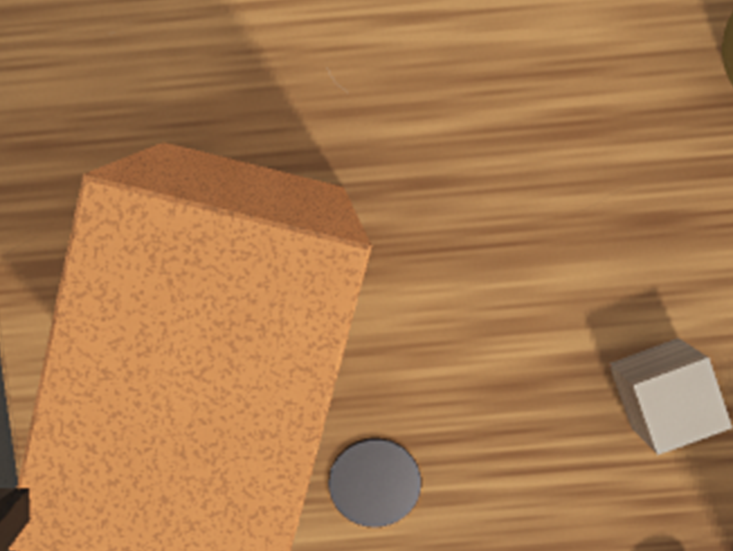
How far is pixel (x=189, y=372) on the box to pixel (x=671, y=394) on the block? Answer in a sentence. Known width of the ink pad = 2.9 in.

Measured point to point, pixel (x=189, y=372) on the box and pixel (x=671, y=394) on the block are 5.4 in apart.

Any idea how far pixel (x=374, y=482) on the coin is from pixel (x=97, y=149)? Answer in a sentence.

Measured point to point, pixel (x=374, y=482) on the coin and pixel (x=97, y=149) are 4.5 in apart.

